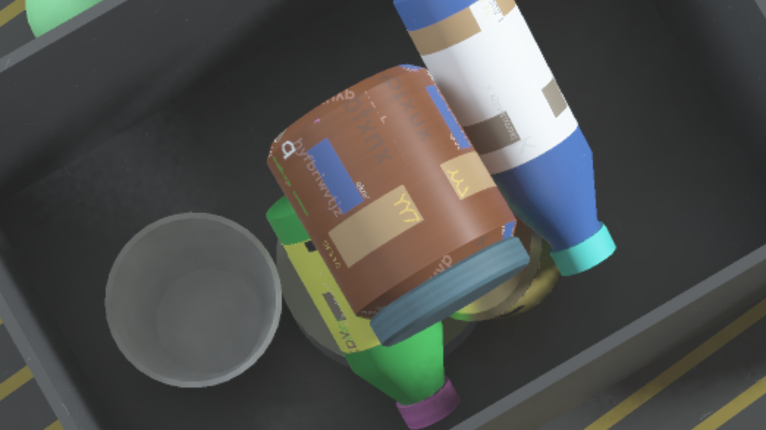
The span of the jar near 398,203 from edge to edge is 8.6 cm.
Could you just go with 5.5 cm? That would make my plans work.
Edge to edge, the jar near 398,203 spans 8.6 cm.
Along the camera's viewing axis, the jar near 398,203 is 119.7 cm out.
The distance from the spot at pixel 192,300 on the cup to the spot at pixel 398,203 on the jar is 25.5 cm.
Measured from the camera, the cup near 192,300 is 142 cm away.
